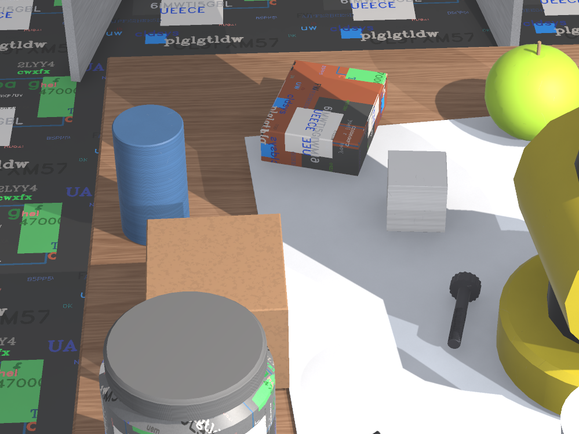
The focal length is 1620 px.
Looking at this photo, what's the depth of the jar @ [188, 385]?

78.3 cm

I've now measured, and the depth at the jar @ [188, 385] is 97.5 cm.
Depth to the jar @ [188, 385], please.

97.5 cm

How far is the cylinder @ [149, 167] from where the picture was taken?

127.2 cm

